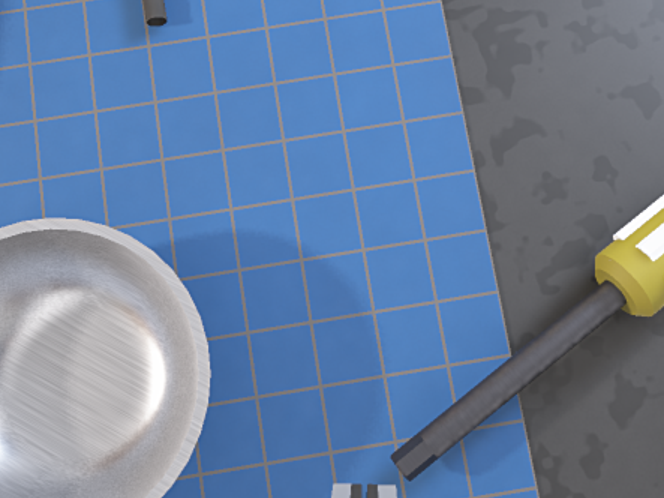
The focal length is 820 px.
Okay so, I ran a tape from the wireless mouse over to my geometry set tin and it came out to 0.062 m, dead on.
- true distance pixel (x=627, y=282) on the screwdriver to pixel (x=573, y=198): 0.037 m
